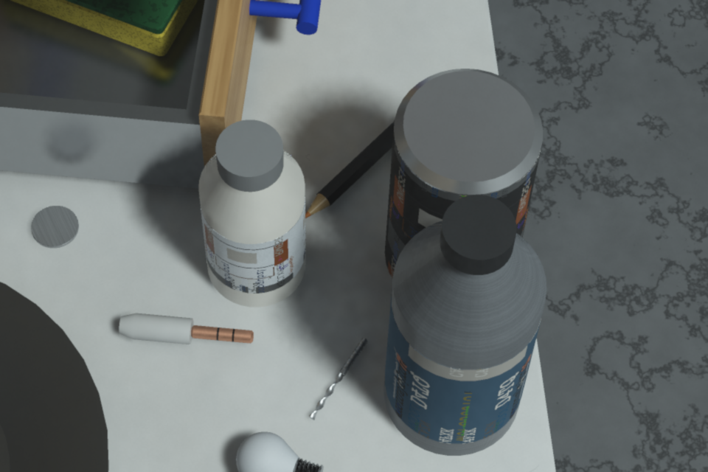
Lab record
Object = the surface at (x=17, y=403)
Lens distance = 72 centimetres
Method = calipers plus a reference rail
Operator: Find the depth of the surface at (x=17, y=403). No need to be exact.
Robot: 72 centimetres.
